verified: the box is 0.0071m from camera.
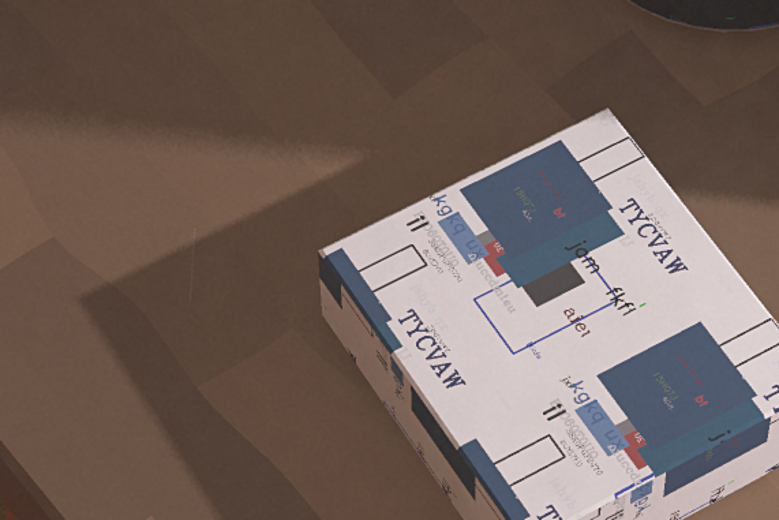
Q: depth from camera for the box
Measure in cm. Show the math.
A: 0.0071m can't be right, so I'll go by the picture.
Physical size ≈ 7.6 cm
Edge pixels: (418, 451), (715, 246)
Apparent size = √((715 - 418)² + (451 - 246)²) = 361 px
Focal length ≈ 3040 px
Depth = focal length · physical size / apparent size = 3040 · 7.6 / 361 = 64.0 cm
